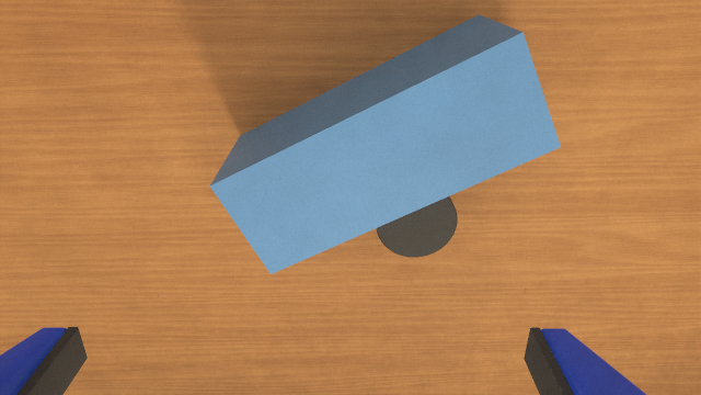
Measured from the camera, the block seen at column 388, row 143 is 7.9 inches away.
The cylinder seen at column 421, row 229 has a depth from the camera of 10.5 inches.
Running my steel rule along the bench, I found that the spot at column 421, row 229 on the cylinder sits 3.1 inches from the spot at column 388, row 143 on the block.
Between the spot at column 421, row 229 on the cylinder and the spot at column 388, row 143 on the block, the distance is 3.1 inches.
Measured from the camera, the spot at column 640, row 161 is 10.9 inches away.
